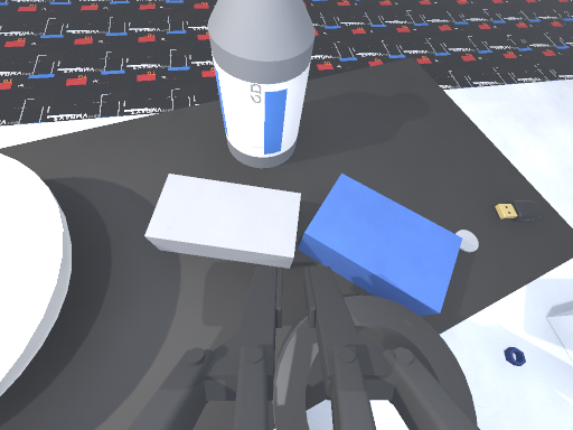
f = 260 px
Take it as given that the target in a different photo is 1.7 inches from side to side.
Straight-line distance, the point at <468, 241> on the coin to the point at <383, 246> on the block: 3.7 inches.
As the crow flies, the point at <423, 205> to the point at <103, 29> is 65.8 inches.
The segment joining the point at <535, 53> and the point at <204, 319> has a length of 87.4 inches.
